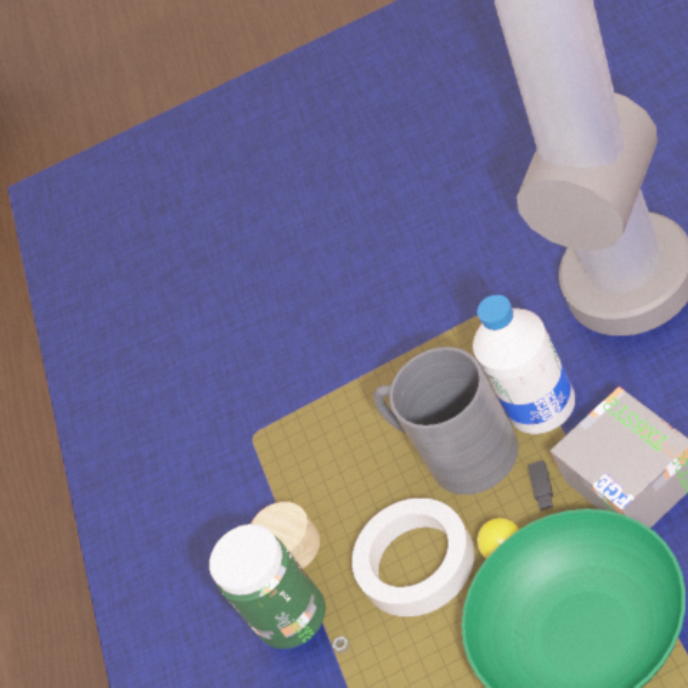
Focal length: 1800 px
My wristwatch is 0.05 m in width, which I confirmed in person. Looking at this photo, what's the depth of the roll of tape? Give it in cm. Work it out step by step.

Physical size: about 10.5 cm
Opposite edges: (364, 590), (462, 524)
Apparent size = sqrt((462 - 364)^2 + (590 - 524)^2) = 118 px
Distance from the camera = focal length * physical size / apparent size = 1800 * 10.5 / 118 = 160.2 cm
